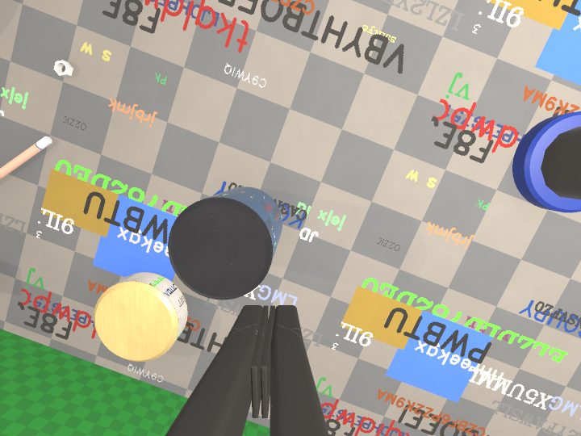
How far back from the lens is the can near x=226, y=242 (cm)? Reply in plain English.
Around 22.3 cm.

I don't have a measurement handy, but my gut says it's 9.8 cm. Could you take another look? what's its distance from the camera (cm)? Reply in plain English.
Depth: 22.3 cm.

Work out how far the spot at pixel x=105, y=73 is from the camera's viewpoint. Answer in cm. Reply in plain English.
Somewhere near 31.4 cm.

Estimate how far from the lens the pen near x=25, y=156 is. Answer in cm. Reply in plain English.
I'd estimate 32.3 cm.

